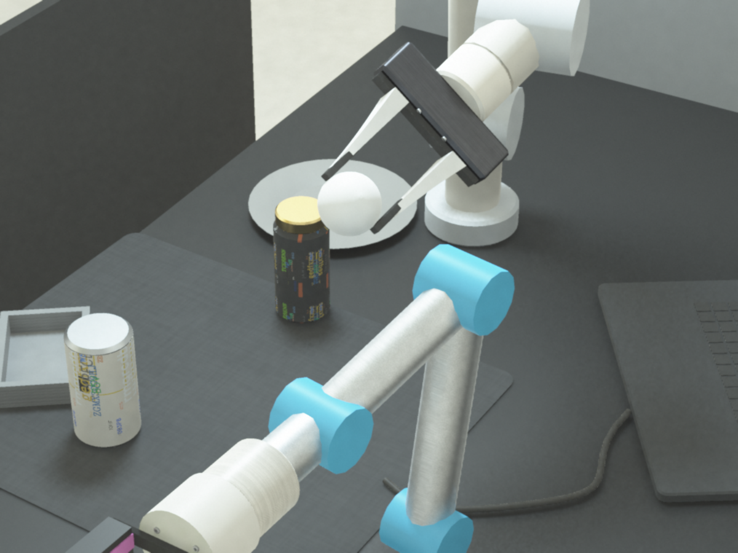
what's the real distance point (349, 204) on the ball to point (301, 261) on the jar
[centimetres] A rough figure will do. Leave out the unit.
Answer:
33
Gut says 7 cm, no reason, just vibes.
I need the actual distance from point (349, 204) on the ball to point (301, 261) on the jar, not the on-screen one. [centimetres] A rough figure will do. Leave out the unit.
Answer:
33
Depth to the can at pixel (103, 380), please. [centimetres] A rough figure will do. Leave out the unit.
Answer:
161
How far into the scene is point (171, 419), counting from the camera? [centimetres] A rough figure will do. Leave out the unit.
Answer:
170
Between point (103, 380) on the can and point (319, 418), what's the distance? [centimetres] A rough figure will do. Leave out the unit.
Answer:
41
